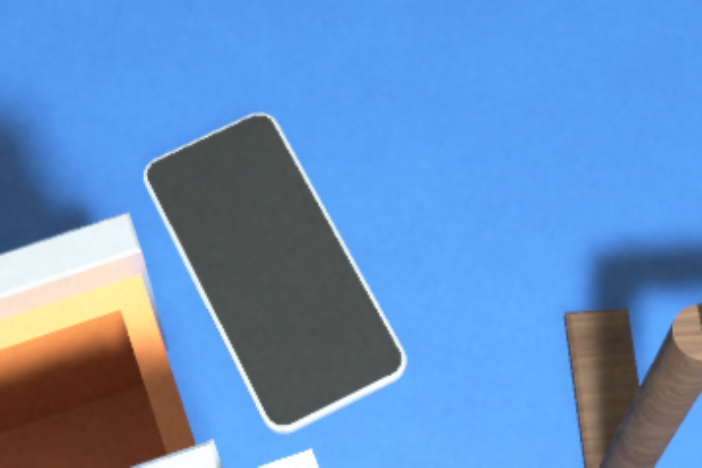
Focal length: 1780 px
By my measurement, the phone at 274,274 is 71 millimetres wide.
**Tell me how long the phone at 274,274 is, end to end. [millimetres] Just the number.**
148

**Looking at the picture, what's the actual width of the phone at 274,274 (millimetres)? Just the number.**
71

